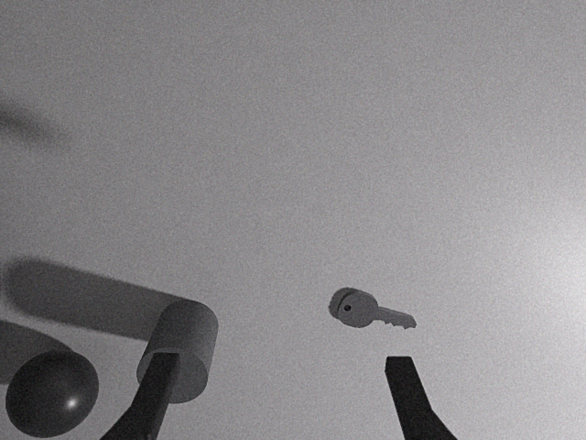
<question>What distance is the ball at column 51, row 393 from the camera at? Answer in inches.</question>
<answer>Roughly 8.1in.</answer>
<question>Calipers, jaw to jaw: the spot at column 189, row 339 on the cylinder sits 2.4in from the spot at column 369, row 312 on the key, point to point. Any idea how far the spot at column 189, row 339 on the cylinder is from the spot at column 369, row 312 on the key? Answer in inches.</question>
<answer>2.4in</answer>
